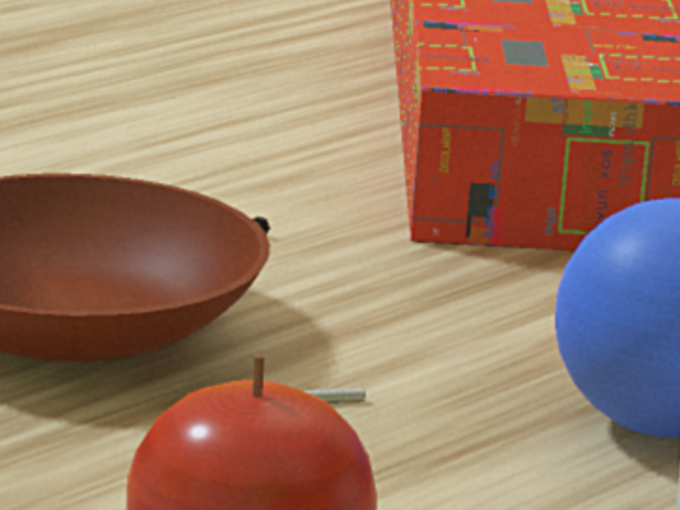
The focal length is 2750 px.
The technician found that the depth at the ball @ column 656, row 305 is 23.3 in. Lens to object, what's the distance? 23.3 in
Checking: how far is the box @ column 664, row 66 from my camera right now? Approximately 29.3 in
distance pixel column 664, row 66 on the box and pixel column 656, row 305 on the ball Approximately 6.5 in
